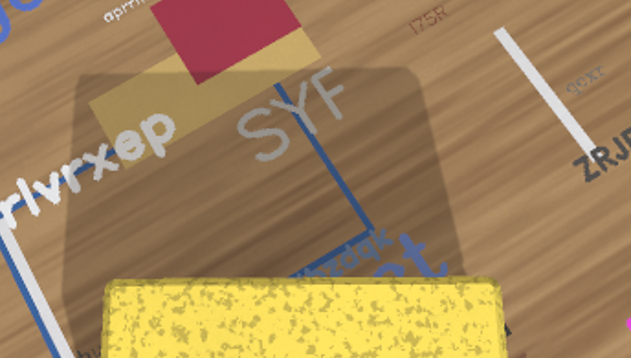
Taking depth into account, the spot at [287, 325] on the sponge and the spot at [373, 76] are 8.5 centimetres apart.
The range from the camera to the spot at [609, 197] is 26.1 centimetres.
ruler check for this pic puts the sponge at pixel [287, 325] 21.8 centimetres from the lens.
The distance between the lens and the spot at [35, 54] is 27.4 centimetres.
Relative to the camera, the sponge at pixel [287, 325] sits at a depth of 21.8 centimetres.
